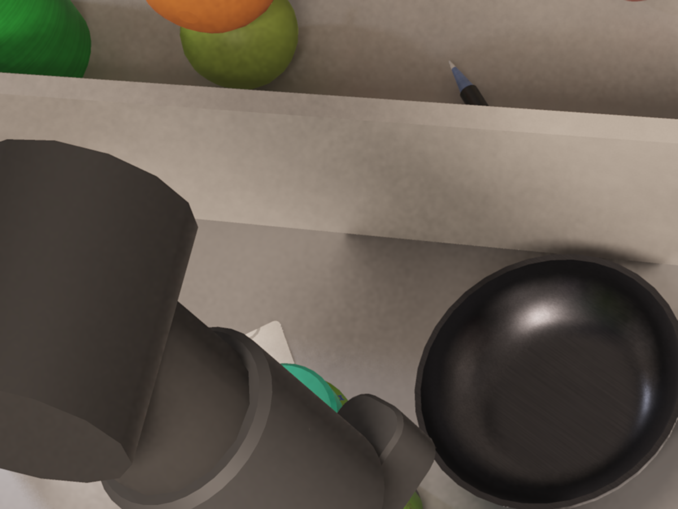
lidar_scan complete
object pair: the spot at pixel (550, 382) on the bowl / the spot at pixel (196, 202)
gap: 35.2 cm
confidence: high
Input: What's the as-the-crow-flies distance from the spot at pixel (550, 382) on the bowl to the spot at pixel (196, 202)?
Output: 35.2 cm
